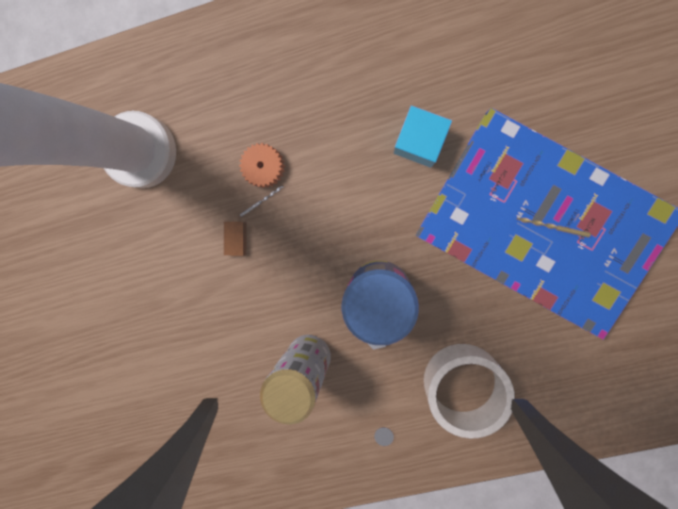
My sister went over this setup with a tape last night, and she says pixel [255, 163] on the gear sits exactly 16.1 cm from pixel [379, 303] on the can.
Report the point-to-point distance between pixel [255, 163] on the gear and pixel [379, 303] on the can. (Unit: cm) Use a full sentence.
Taking depth into account, pixel [255, 163] on the gear and pixel [379, 303] on the can are 16.1 cm apart.
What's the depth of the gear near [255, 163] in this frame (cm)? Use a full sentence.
The depth at the gear near [255, 163] is 35.7 cm.
